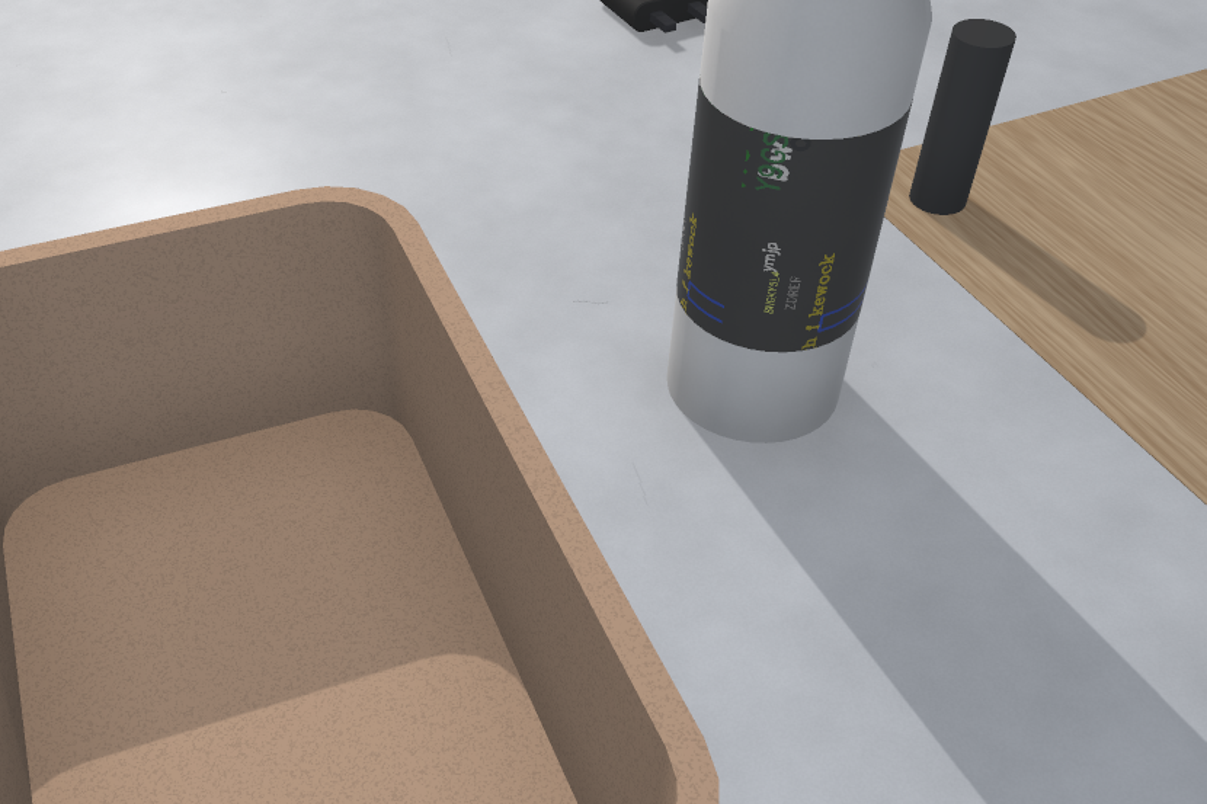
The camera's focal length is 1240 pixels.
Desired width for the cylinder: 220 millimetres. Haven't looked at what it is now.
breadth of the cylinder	23 millimetres
